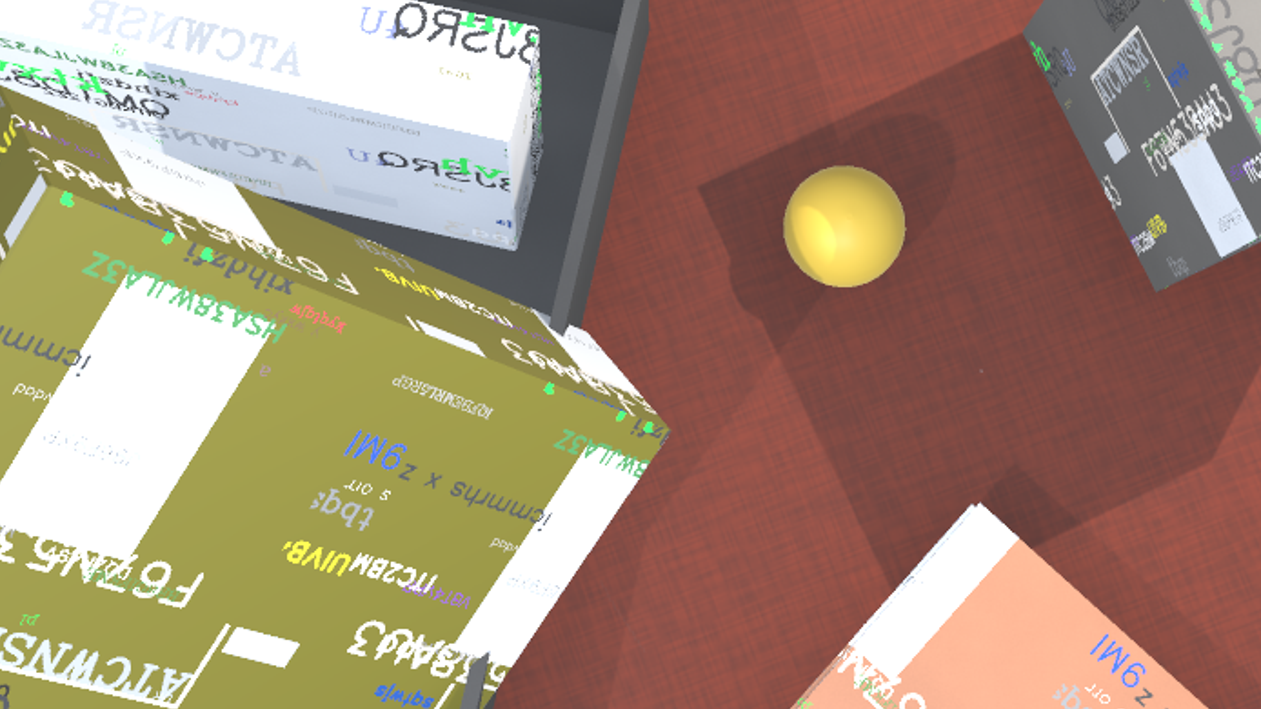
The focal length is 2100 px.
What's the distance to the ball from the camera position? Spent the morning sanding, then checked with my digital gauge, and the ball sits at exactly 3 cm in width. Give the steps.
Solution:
True size = 3.0 cm (as stated)
Opposite edges: (784, 226), (903, 226)
Size in the image = 903 − 784 = 119 px
Distance from the camera = focal length × true size ÷ size in the image = 2100 × 3.0 ÷ 119 = 52.9 cm
